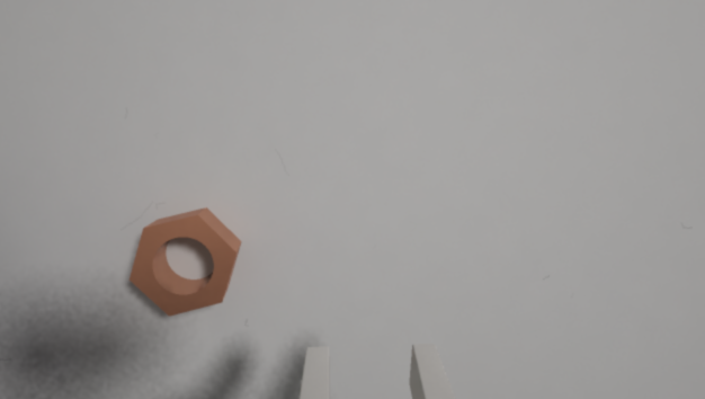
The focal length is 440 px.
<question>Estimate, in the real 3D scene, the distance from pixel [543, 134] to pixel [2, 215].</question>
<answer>0.249 m</answer>
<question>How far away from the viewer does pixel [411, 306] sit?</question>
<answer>0.22 m</answer>
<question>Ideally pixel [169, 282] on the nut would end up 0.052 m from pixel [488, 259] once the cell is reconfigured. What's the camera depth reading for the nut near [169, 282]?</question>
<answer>0.19 m</answer>
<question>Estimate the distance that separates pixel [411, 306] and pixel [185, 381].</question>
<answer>0.113 m</answer>
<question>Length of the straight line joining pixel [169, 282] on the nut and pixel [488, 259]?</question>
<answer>0.149 m</answer>
